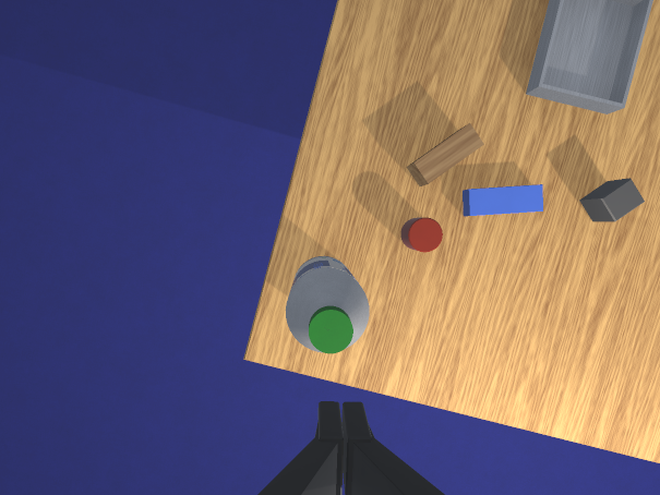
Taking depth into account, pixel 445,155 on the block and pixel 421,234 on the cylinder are 8.8 centimetres apart.
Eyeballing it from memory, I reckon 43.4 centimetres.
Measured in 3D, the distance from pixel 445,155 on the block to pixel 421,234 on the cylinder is 8.8 centimetres.
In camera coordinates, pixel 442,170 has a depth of 43.7 centimetres.
